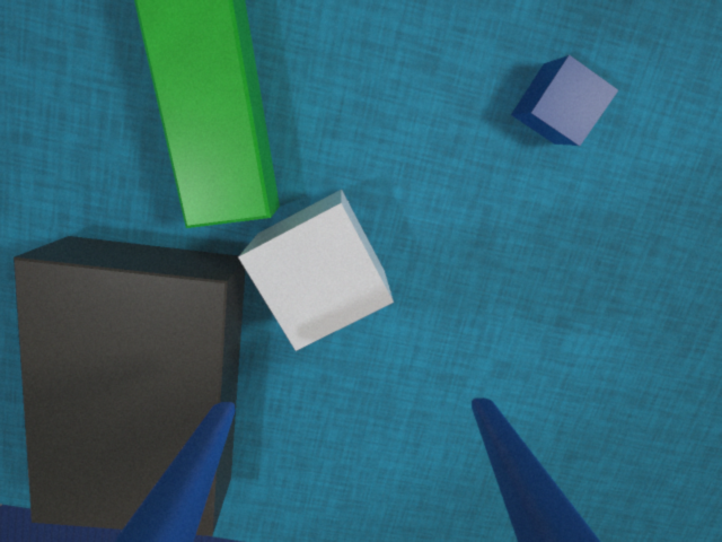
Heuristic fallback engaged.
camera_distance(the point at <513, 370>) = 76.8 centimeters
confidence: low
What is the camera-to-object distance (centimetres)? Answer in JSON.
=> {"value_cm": 23.3}
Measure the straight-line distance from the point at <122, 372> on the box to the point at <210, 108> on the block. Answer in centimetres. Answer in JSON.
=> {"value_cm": 10.4}
